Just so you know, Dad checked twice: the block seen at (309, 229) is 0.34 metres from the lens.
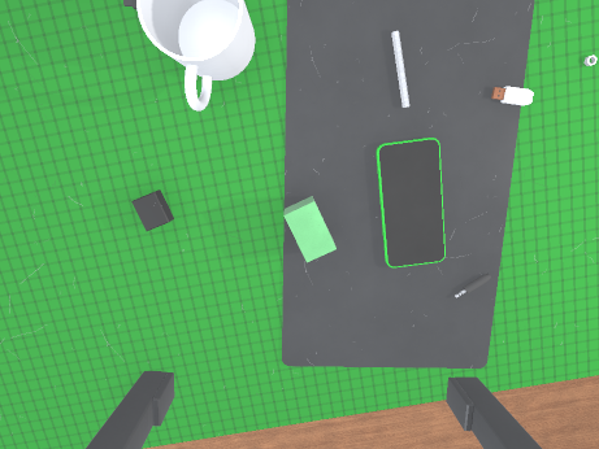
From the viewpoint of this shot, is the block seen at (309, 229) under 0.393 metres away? yes
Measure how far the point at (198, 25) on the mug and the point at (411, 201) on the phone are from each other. I get 0.241 metres.
